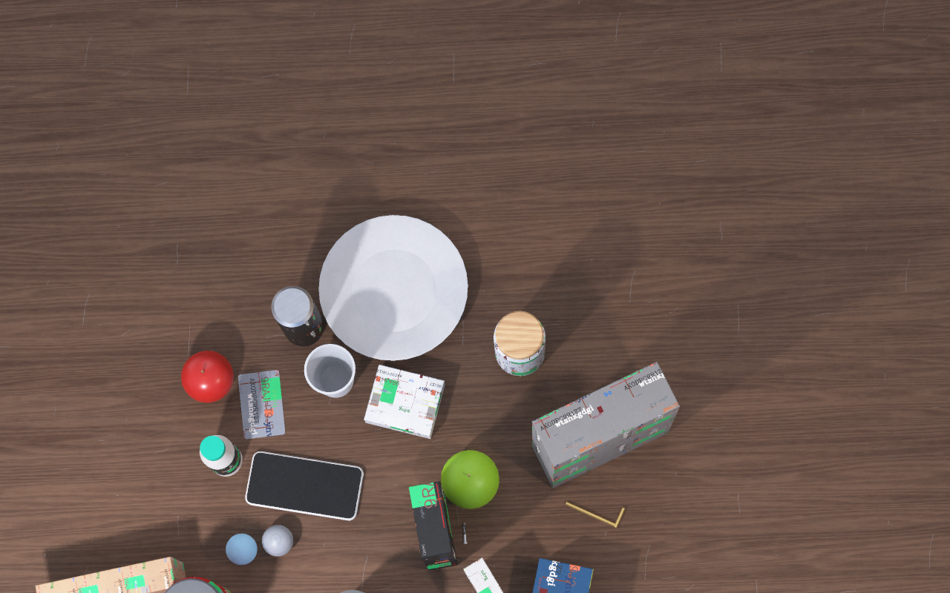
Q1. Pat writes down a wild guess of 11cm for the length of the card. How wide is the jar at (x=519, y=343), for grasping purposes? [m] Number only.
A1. 0.06

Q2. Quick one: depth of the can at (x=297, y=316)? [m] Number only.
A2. 2.46

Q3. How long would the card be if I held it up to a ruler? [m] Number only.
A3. 0.08

